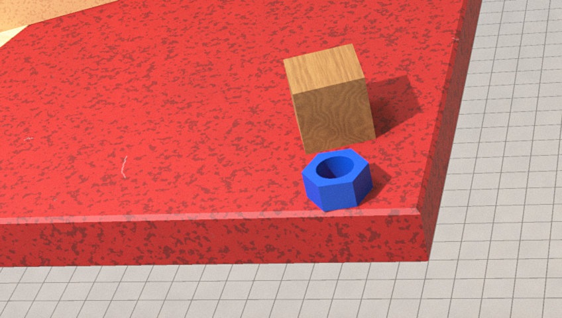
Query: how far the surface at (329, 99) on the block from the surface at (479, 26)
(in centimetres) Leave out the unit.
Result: 168.5
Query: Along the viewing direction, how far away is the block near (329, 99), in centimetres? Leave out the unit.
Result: 63.1
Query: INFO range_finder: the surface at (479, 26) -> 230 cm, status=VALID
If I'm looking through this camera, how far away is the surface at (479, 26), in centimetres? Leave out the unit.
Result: 230
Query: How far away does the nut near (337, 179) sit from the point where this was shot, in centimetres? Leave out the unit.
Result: 60.5
